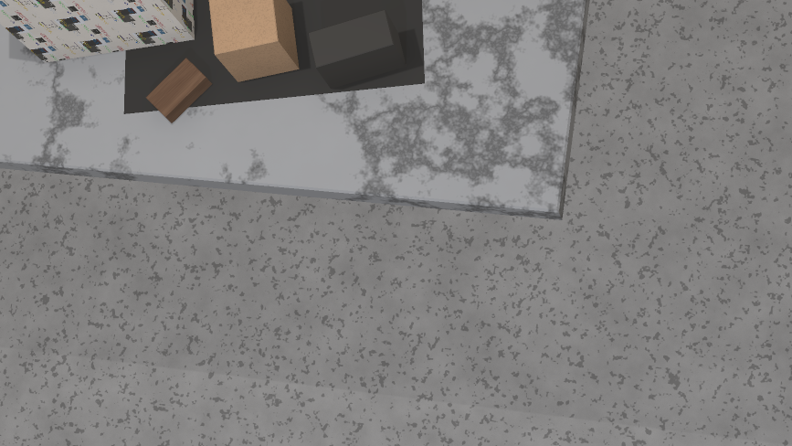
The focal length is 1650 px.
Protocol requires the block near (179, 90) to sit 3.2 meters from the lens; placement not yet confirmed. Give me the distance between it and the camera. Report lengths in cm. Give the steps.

Actual span ≈ 5.4 cm
Edges: (159, 110), (199, 70)
Span in pixels = sqrt((199 - 159)^2 + (110 - 70)^2) = 57 px
Depth = focal length * actual span / span in pixels = 1650 * 5.4 / 57 = 156.3 cm
